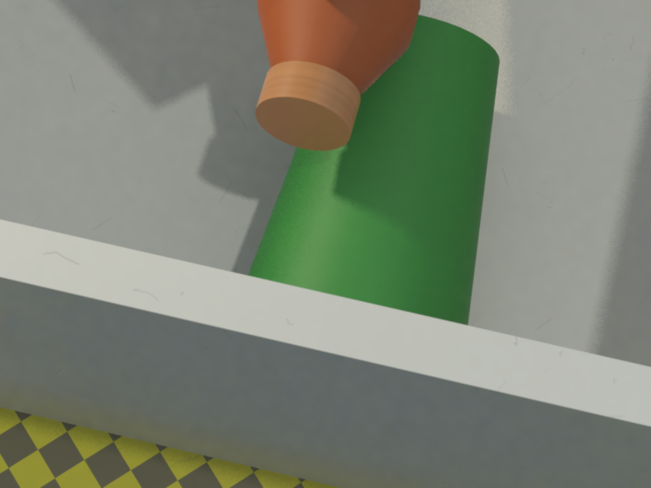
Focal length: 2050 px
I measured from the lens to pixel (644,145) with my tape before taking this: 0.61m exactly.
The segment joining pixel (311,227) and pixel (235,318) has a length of 0.14m.
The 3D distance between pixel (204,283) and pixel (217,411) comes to 0.1m.
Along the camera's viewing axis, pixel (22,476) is 0.59m out.
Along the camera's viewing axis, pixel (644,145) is 0.61m out.
